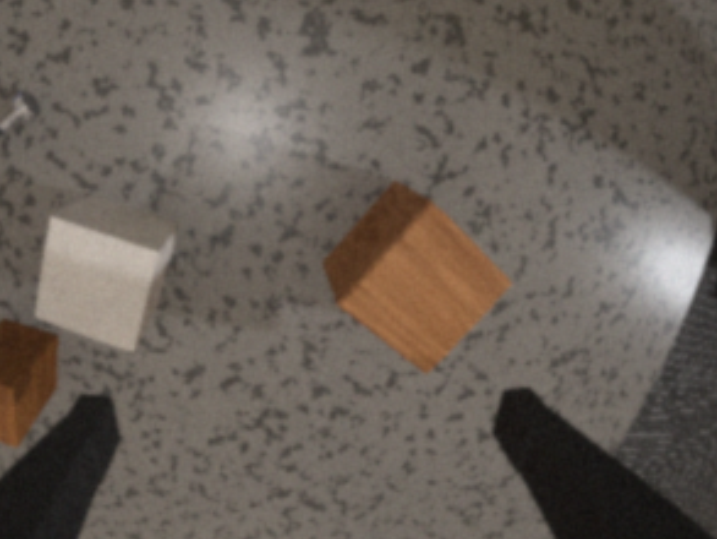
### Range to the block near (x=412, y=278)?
About 11.2 cm.

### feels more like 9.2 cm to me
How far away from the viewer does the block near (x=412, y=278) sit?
Its depth is about 11.2 cm.

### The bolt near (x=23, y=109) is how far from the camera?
The depth is 10 cm.

